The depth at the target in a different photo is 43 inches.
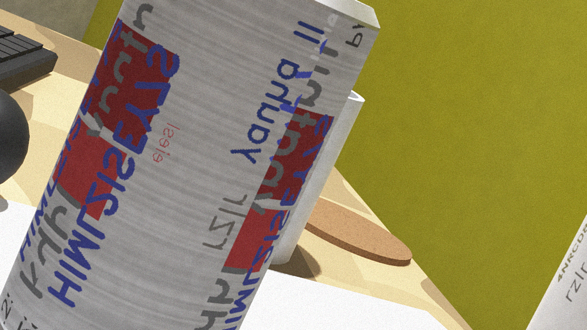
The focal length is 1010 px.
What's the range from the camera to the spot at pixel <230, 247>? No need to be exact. 10 inches
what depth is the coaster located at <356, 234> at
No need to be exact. 22 inches
